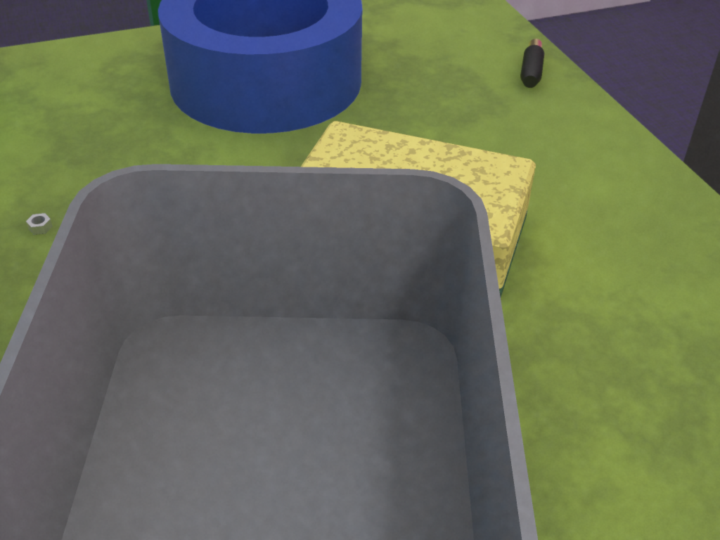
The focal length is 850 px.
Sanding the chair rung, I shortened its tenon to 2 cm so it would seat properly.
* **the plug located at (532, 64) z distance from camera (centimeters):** 51
